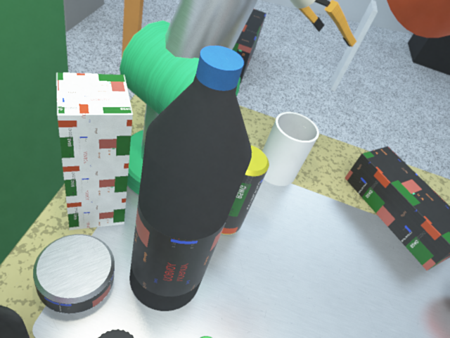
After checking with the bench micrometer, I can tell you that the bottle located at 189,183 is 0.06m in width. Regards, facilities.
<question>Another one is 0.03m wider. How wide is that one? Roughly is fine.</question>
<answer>0.09m</answer>
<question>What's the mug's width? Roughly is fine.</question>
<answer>about 0.05m</answer>
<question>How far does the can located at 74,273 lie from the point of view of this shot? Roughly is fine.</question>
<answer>about 0.3m</answer>
